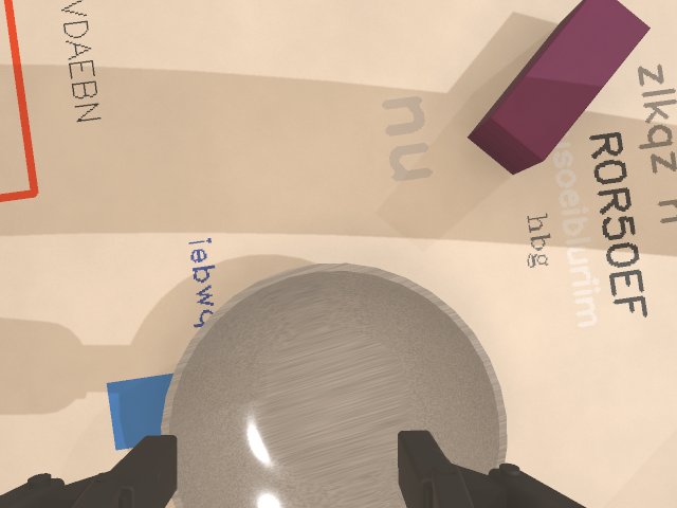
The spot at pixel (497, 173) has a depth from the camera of 218 mm.
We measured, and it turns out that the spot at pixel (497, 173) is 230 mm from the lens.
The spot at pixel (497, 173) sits 230 mm from the camera.
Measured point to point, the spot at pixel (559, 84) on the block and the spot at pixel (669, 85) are 83 mm apart.
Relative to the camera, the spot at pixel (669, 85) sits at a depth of 233 mm.
